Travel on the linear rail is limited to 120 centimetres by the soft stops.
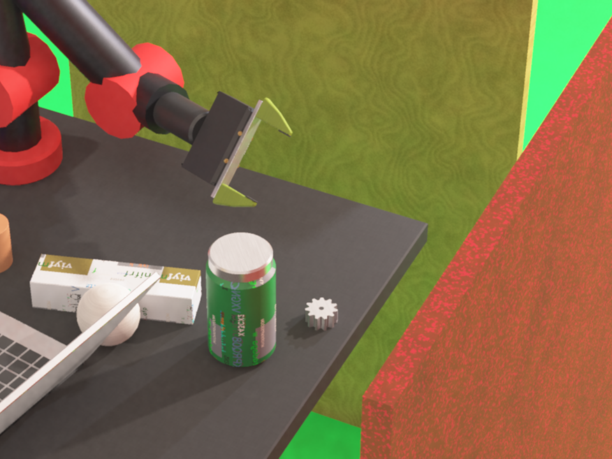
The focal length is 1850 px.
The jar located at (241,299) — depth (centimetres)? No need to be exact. 189 centimetres
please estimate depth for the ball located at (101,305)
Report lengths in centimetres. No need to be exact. 194 centimetres
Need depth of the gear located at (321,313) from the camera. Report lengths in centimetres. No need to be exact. 200 centimetres
